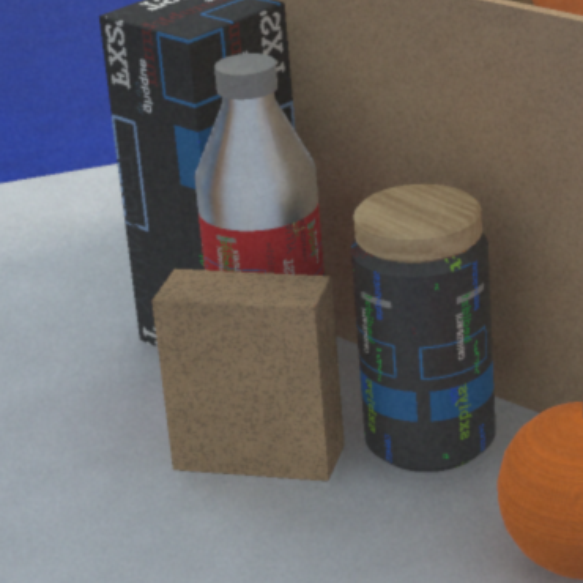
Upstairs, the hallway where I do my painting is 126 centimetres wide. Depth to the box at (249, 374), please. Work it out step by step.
Real size ≈ 8.6 cm
Endpoints: (162, 382), (338, 368)
Size in pixels = √((338 - 162)² + (382 - 368)²) = 177 px
Focal length ≈ 1840 px
Distance = focal length × real size / size in pixels = 1840 × 8.6 / 177 = 89.4 cm
